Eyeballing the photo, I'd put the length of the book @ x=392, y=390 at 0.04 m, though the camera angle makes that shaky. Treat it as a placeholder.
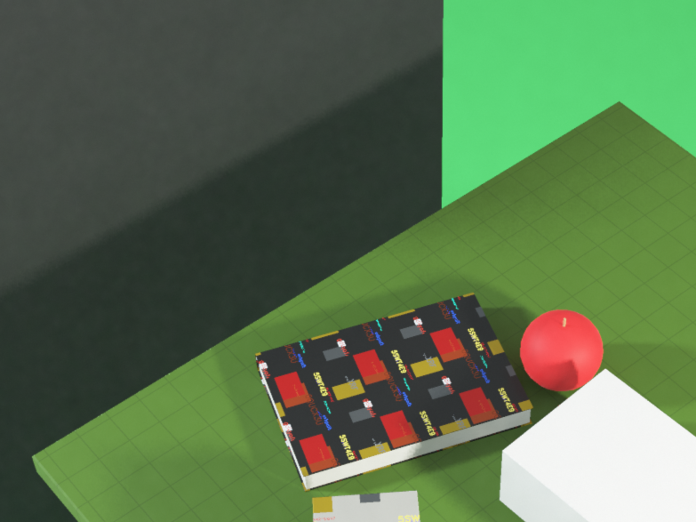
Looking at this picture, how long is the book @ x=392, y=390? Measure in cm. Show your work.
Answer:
Distance ≈ 153.2 cm
Opposite edges: (278, 423), (505, 354)
Apparent size = √((505 - 278)² + (423 - 354)²) = 237 px
Focal length ≈ 1570 px
Real size = distance · apparent size / focal length = 153.2 · 237 / 1570 = 23.1 cm
